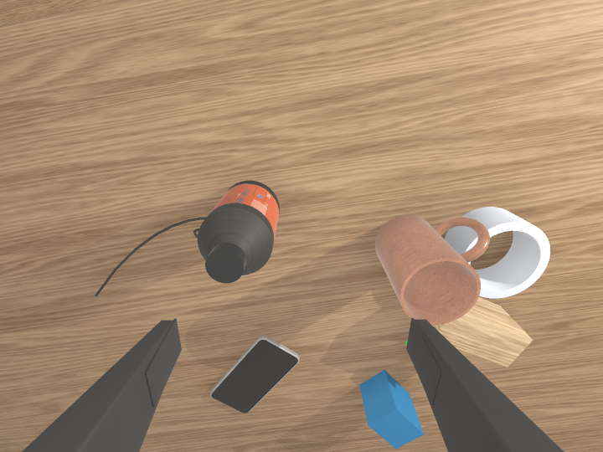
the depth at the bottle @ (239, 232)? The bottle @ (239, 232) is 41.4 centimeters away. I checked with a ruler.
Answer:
41.4 centimeters
